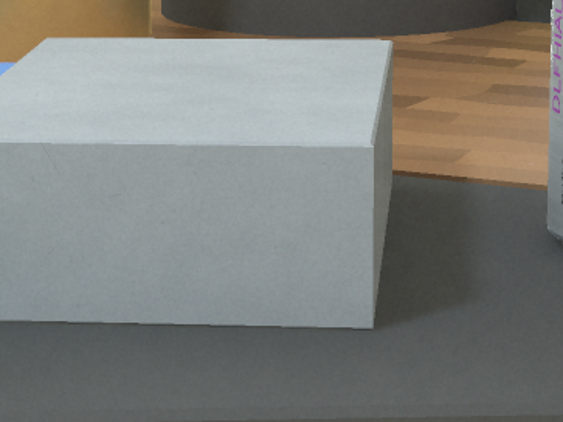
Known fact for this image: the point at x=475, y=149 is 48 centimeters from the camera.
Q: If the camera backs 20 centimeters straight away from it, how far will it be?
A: 68 centimeters
